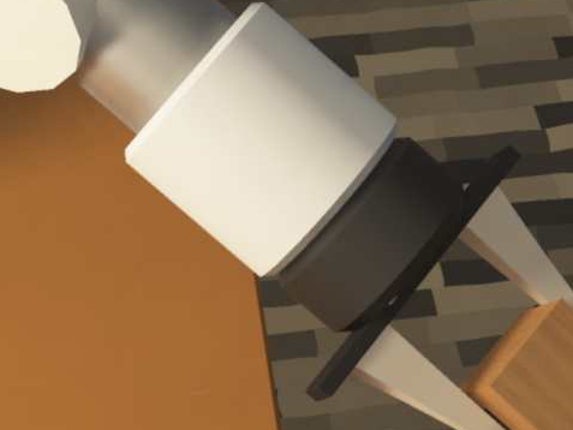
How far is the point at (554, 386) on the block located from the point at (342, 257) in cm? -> 8.8 cm
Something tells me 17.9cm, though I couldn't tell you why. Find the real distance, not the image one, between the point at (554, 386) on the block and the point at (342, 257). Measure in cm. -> 8.8 cm
